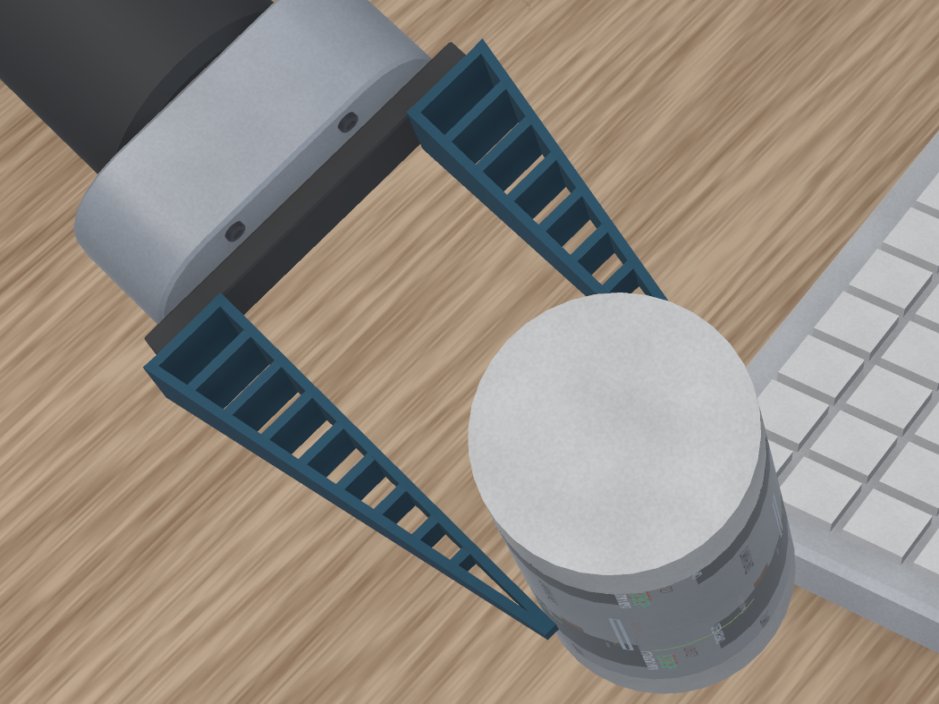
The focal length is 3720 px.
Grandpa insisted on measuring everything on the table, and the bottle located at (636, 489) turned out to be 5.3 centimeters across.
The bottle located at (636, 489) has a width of 5.3 centimeters.
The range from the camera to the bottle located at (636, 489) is 69.9 centimeters.
